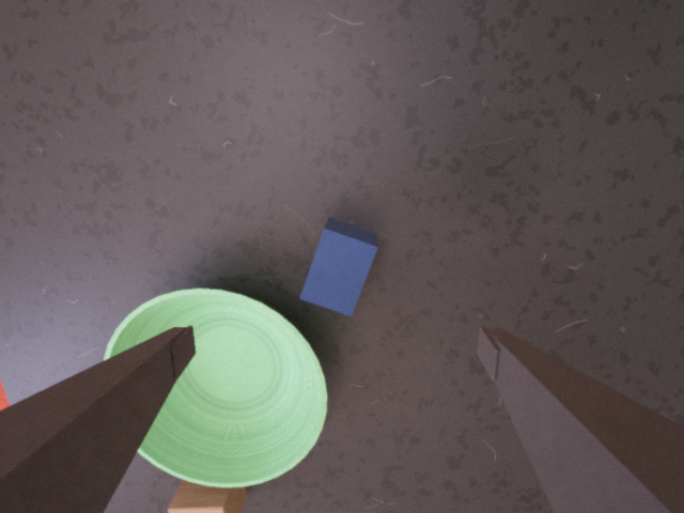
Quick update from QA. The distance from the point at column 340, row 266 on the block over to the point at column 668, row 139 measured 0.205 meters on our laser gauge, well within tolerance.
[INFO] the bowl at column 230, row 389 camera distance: 0.302 meters
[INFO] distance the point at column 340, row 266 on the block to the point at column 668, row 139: 0.205 meters
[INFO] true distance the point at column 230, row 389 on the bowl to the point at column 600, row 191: 0.277 meters
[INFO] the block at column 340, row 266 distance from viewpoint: 0.24 meters
